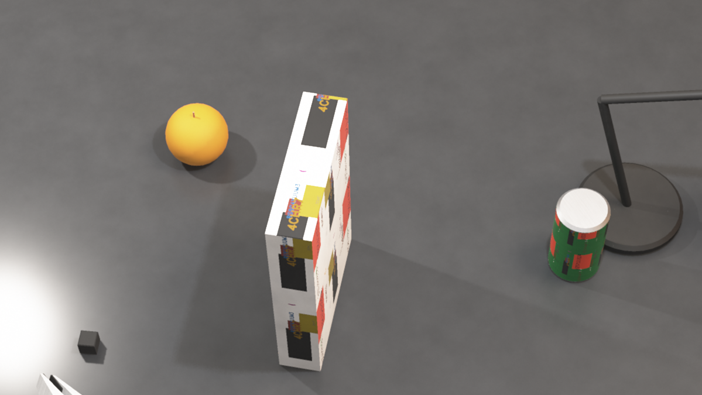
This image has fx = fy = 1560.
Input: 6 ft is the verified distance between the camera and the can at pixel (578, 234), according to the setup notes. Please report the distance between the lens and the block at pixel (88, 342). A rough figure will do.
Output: 6 ft
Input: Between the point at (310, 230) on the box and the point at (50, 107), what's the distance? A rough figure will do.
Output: 2 ft
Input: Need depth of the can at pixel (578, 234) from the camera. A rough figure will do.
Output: 6 ft
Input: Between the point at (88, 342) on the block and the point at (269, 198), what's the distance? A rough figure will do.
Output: 1 ft
